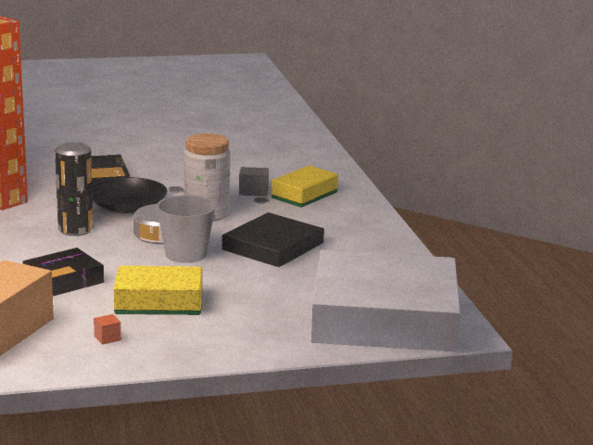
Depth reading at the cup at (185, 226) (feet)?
6
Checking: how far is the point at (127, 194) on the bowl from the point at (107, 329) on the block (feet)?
1.7
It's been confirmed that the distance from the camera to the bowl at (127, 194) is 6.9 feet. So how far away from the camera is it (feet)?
6.9
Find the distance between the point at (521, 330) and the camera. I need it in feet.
11.5
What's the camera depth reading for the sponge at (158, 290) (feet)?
5.6
